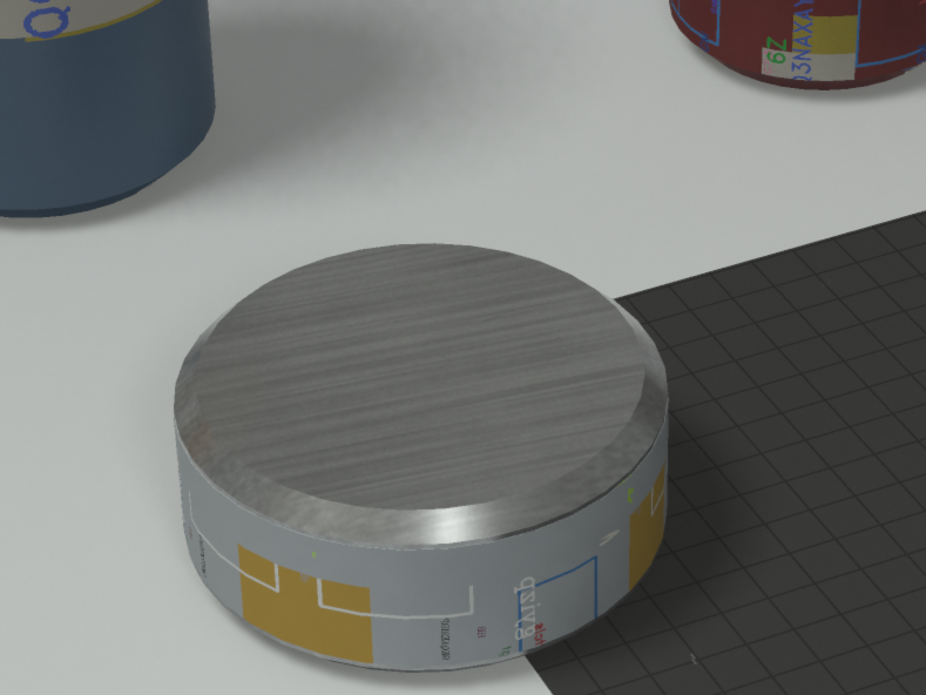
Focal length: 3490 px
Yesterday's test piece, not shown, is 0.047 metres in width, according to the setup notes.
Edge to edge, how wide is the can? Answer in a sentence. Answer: Width-wise, the can comes in at 0.083 metres.
